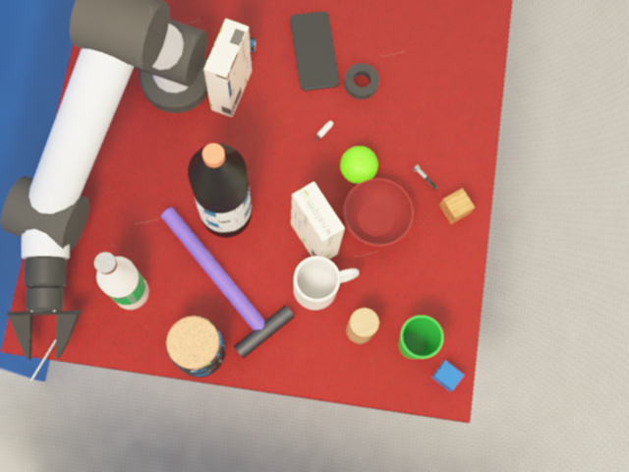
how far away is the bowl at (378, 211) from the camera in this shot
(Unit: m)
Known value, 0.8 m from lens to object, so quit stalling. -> 0.8 m
